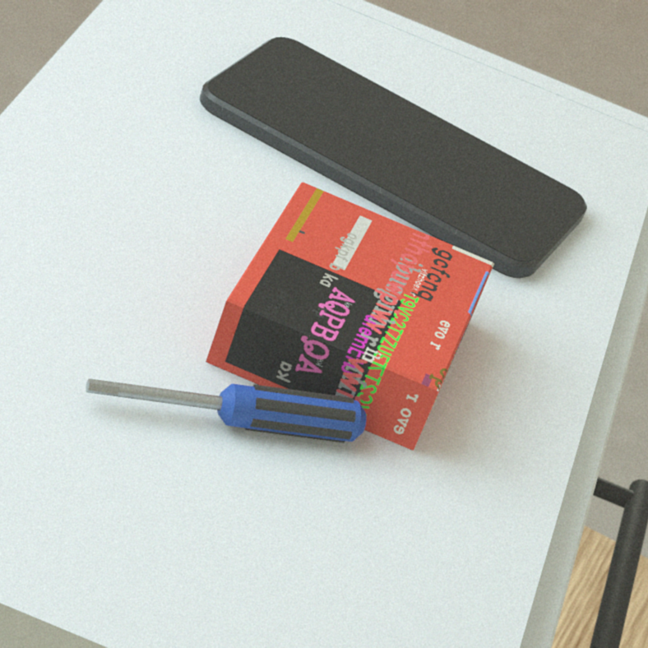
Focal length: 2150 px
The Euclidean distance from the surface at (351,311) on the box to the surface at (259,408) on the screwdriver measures 0.05 meters.
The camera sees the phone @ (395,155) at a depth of 0.86 meters.
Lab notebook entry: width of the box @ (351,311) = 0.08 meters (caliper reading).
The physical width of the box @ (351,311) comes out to 0.08 meters.
